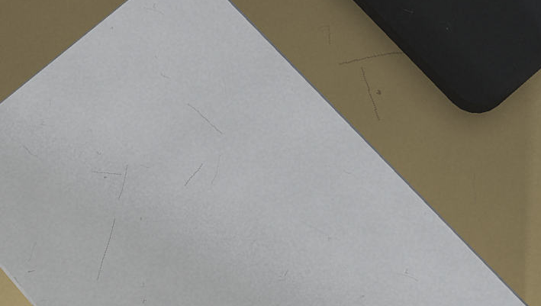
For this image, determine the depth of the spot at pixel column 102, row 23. about 27.4 cm
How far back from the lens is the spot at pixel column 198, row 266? about 25.6 cm
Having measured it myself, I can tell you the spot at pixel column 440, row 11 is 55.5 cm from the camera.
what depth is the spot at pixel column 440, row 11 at 55.5 cm
